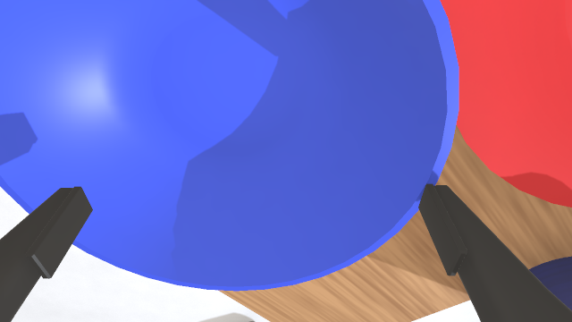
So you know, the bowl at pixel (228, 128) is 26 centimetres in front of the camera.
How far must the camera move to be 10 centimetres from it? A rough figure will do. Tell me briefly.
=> It works out to 16 centimetres.
